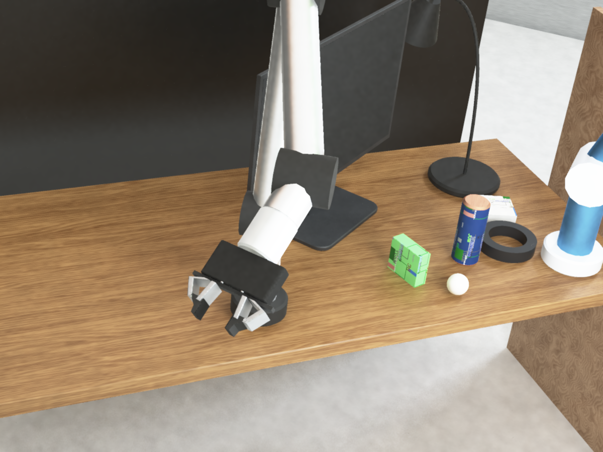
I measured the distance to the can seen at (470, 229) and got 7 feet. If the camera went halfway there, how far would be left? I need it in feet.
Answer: 3.5
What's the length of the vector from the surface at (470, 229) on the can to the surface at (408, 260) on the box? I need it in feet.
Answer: 0.5
